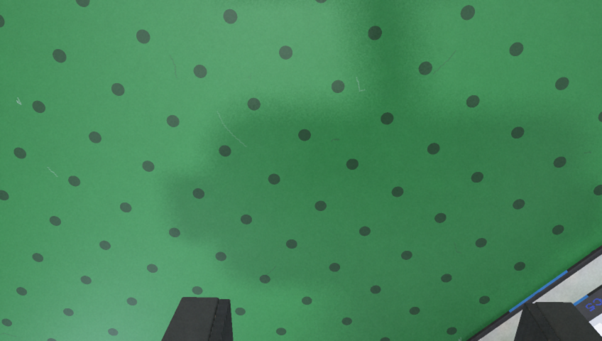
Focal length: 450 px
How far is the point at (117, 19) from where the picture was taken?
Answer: Close to 11.4 centimeters.
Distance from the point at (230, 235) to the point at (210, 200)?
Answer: 1.3 centimeters
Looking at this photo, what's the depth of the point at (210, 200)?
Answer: 13.6 centimeters from the camera.
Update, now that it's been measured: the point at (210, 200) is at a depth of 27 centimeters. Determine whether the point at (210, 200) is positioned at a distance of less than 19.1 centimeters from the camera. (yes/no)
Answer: No
